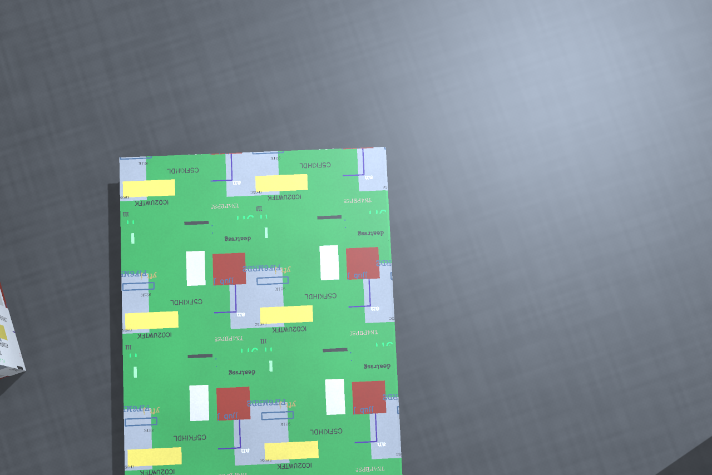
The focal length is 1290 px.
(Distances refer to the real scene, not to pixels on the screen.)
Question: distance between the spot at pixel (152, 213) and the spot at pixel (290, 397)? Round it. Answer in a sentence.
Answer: A straight line from the spot at pixel (152, 213) to the spot at pixel (290, 397) would be 10 cm long.

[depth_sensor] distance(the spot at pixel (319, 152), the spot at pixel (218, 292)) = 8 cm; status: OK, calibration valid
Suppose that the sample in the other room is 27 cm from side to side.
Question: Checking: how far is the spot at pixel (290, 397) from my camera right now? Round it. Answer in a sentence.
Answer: Measured from the camera, the spot at pixel (290, 397) is 58 cm away.

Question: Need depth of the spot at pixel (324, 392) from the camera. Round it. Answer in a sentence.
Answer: The spot at pixel (324, 392) is at a depth of 58 cm.

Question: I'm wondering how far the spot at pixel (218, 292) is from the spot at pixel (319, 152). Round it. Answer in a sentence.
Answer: Measured point to point, the spot at pixel (319, 152) and the spot at pixel (218, 292) are 8 cm apart.

